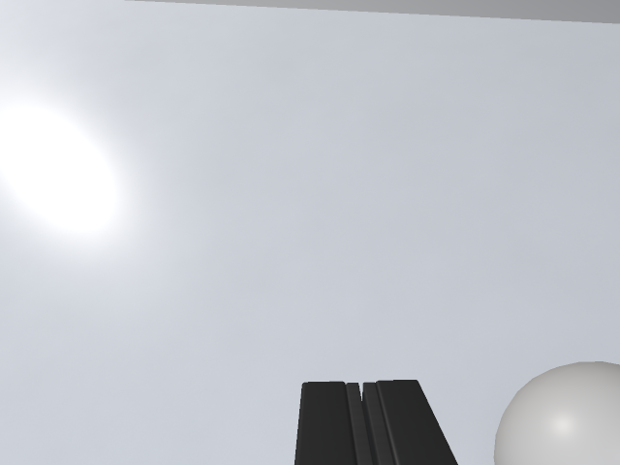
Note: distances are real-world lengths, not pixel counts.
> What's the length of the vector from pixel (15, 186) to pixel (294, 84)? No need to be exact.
Around 19cm.
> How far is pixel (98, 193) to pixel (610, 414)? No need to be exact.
Around 28cm.
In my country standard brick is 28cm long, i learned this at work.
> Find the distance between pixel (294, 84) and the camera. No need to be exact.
Around 34cm.
